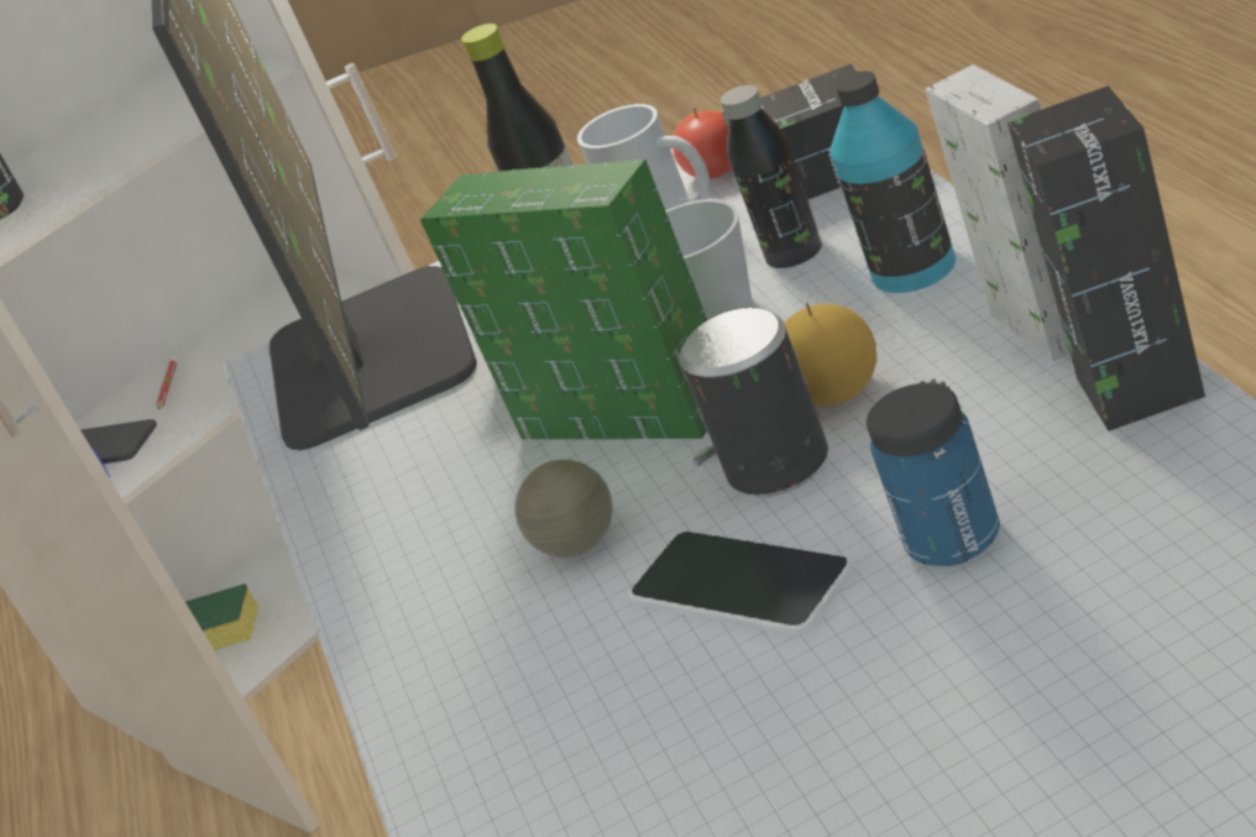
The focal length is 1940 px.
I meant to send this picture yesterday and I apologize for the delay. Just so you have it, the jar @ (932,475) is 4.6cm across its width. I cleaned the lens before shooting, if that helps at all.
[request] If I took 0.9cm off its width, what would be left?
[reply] 3.7cm
